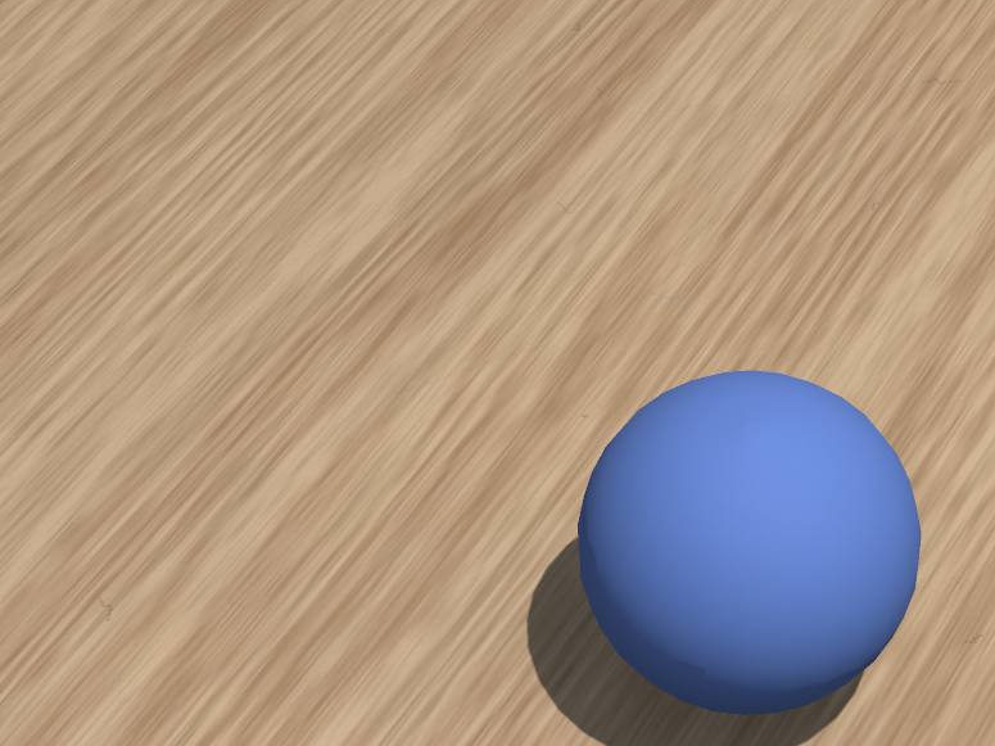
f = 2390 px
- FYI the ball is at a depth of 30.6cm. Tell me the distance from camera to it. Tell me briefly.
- 30.6cm, going by the figure you gave.
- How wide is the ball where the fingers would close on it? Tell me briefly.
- 4.6cm
